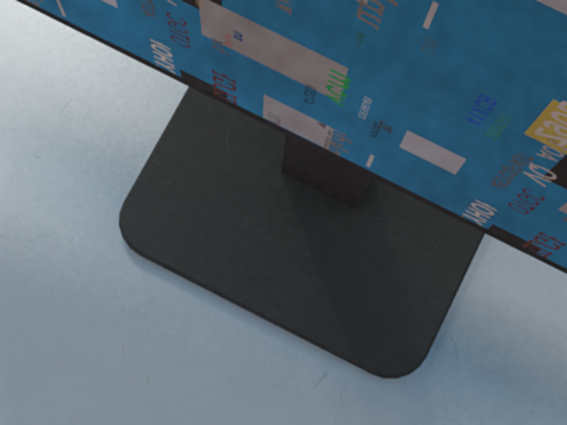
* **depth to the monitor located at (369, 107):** 18.6in.
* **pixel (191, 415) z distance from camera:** 25.9in.
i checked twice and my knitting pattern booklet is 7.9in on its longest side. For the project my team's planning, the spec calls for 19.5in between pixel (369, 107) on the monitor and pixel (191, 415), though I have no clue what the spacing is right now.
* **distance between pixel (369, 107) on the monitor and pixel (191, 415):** 10.8in.
